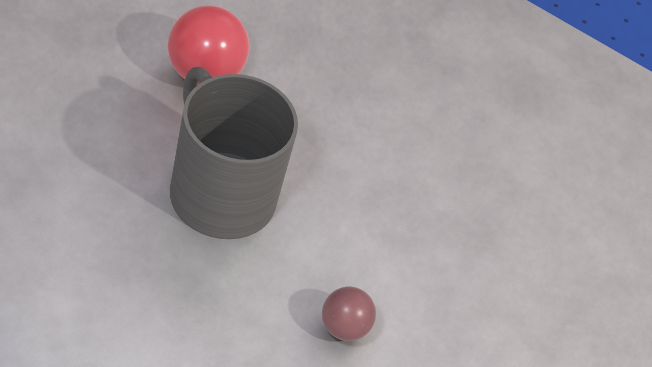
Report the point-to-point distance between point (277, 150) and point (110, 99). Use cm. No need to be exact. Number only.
15

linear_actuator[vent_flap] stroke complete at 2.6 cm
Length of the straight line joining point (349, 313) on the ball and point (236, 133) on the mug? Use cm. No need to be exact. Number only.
18

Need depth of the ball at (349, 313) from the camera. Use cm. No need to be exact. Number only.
98

